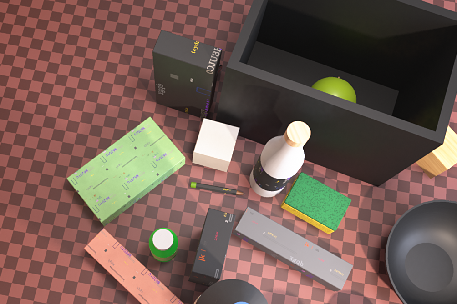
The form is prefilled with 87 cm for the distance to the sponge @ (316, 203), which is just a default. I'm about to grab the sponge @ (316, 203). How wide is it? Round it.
Somewhere near 7 cm.
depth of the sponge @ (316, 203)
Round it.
Its depth is about 83 cm.
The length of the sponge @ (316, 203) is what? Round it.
9 cm.
